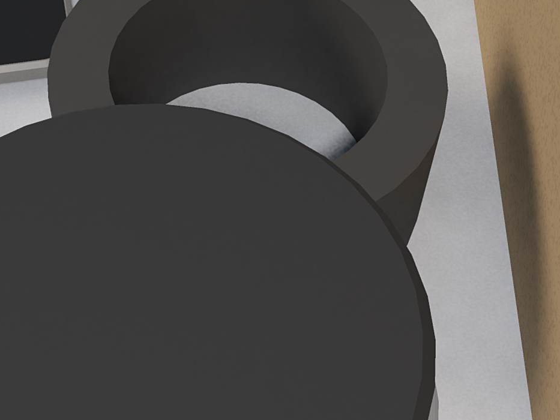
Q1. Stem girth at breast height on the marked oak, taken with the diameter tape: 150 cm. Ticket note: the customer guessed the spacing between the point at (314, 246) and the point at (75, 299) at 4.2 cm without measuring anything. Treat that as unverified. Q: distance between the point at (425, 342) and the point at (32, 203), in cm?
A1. 5.7 cm.

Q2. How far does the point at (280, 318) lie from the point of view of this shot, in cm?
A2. 14.2 cm.

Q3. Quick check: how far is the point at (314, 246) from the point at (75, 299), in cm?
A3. 3.3 cm.

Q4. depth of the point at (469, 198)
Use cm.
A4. 33.5 cm.

